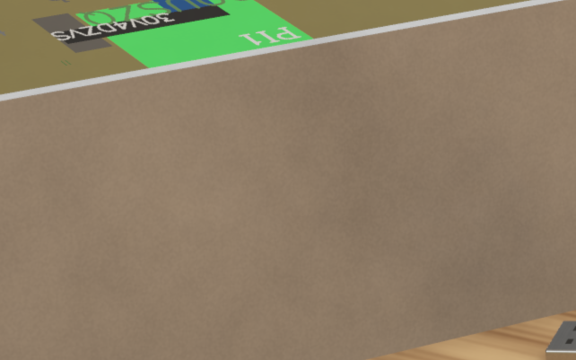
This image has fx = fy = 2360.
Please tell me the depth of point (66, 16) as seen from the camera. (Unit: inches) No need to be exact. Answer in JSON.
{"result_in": 24}
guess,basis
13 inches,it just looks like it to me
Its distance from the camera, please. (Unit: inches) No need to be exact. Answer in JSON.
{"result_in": 24}
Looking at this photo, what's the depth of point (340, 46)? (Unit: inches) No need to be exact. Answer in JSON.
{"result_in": 21}
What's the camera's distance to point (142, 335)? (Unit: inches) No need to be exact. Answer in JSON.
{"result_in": 20}
